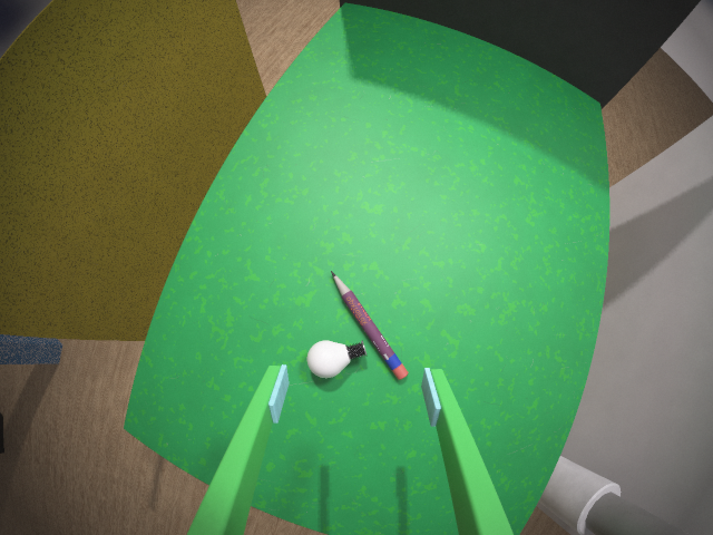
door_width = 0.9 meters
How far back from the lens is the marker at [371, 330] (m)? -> 0.285 meters, roughly.
